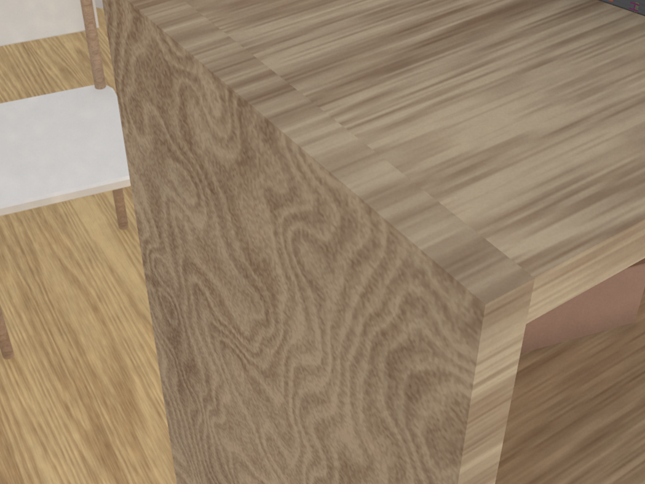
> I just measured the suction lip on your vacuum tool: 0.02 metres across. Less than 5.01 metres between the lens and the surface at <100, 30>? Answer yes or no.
yes
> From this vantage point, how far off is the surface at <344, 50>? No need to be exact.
0.3 metres
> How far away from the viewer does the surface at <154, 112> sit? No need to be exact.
0.34 metres
